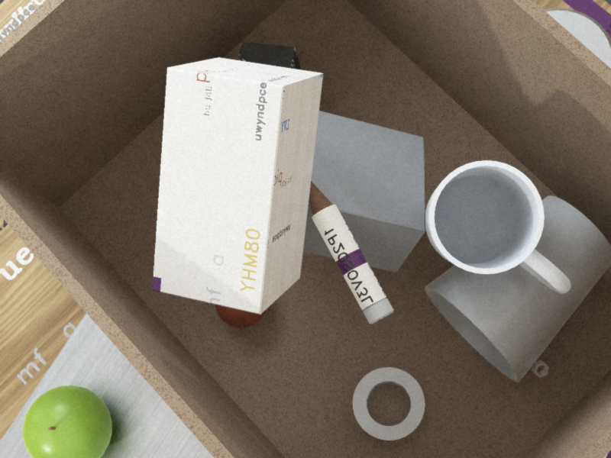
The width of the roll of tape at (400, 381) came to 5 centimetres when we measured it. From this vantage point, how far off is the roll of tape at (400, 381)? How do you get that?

Actual size = 5.0 cm (your figure)
Opposite edges: (353, 403), (424, 403)
Size in pixels = 424 − 353 = 71 px
Focal length ≈ 970 px
Depth = focal length × actual size ÷ size in pixels = 970 × 5.0 ÷ 71 = 68.3 cm
